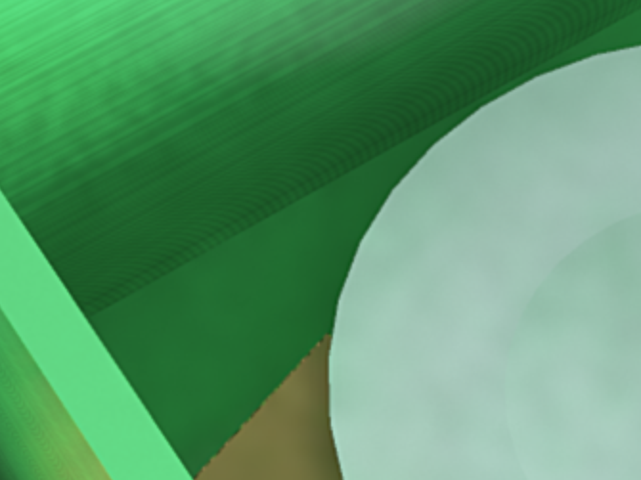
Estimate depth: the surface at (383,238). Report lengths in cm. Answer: Roughly 52.4 cm.
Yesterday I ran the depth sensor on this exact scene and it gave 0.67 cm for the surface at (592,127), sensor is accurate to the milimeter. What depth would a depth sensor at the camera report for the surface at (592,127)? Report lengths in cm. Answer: About 54.2 cm, going by the photo. Is 0.67 cm a typo?
